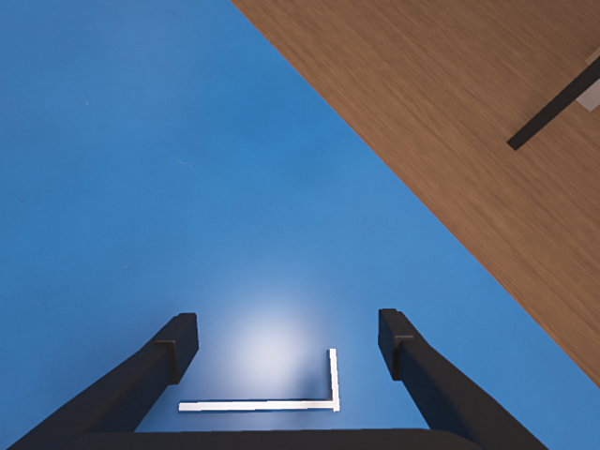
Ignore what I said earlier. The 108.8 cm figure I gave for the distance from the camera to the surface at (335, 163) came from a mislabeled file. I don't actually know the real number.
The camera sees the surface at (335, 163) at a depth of 29.6 cm.
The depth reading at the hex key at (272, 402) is 19.7 cm.
